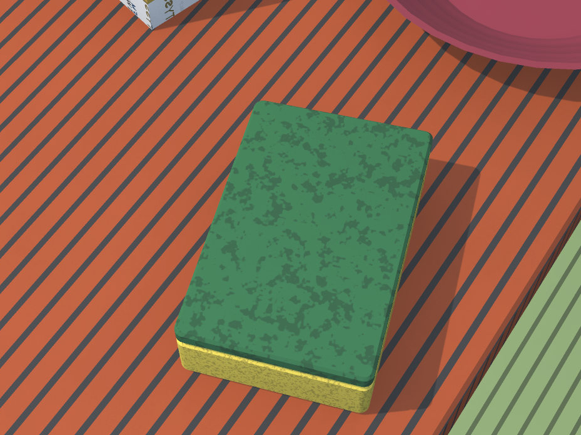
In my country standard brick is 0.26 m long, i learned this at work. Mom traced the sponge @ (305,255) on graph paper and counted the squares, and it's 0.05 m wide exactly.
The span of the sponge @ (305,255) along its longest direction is 0.08 m.
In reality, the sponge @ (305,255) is 0.05 m wide.
